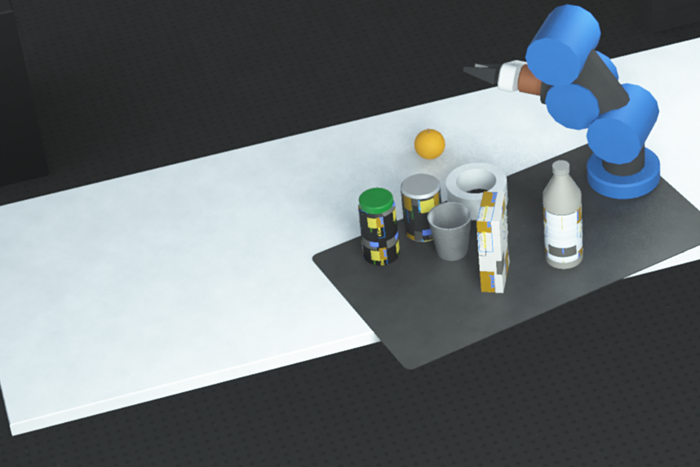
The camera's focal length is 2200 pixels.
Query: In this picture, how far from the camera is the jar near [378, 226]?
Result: about 398 centimetres
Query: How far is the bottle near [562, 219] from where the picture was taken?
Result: about 392 centimetres
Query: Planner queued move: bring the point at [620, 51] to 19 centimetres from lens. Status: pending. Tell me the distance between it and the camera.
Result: about 568 centimetres
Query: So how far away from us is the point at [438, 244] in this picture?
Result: about 402 centimetres
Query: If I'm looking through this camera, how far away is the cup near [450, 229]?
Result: about 398 centimetres
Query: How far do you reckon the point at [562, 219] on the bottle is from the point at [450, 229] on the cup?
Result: about 21 centimetres
